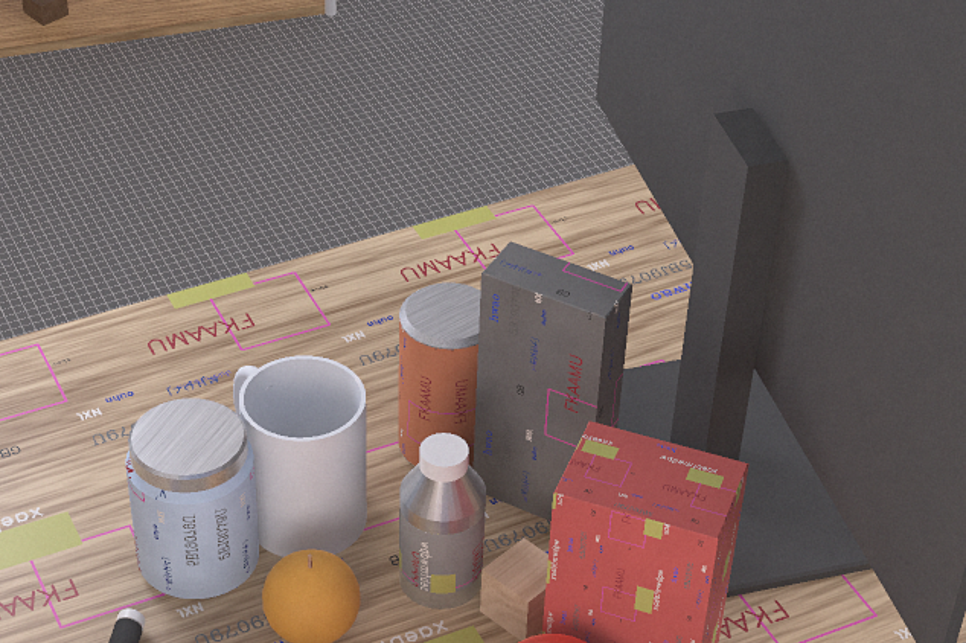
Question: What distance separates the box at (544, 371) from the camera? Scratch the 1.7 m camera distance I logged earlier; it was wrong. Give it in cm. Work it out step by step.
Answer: Physical span ≈ 9.3 cm
Edges: (477, 375), (621, 391)
Apparent span = √((621 - 477)² + (391 - 375)²) = 145 px
Focal length ≈ 2060 px
Depth = focal length × physical span / apparent span = 2060 × 9.3 / 145 = 132.1 cm
